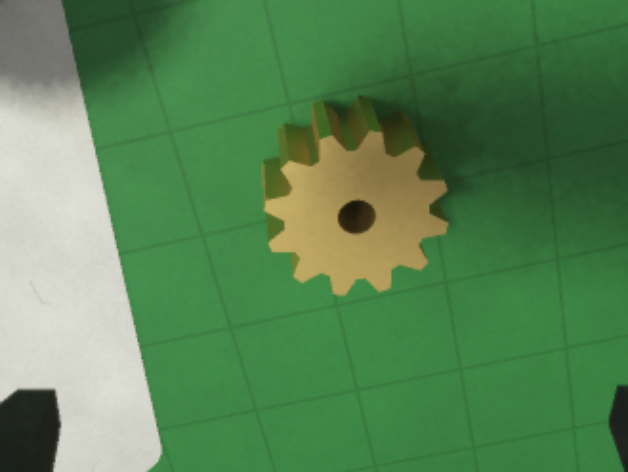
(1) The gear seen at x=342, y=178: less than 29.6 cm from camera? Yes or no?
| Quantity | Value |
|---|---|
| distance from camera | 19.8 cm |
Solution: Yes.
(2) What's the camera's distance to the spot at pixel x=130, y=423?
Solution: 25.4 cm.
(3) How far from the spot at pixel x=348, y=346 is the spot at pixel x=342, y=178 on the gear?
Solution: 6.6 cm.
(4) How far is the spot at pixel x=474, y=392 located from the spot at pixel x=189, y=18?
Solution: 13.2 cm.
